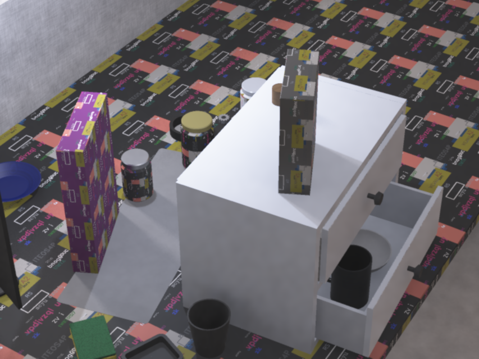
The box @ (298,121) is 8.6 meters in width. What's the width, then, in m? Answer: It looks closer to 0.06 meters, so I'd double-check that 8.6 meters.
